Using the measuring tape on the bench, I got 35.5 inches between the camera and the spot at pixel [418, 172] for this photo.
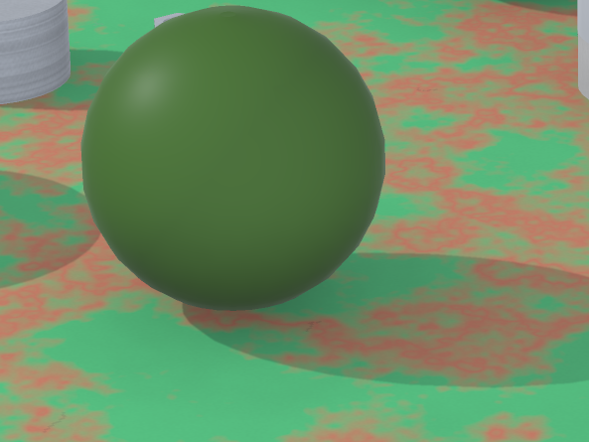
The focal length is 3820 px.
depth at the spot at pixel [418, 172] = 35.5 inches
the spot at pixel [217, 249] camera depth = 31.4 inches
